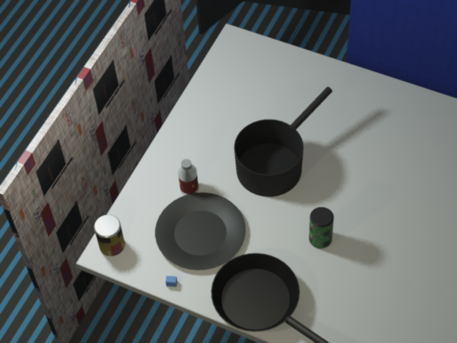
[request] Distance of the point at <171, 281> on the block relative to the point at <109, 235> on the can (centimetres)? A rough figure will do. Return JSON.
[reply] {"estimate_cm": 21}
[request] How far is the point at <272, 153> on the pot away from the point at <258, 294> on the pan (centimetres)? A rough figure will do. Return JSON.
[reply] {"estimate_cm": 48}
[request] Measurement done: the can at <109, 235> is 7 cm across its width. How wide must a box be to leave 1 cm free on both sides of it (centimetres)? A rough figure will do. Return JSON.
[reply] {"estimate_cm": 9}
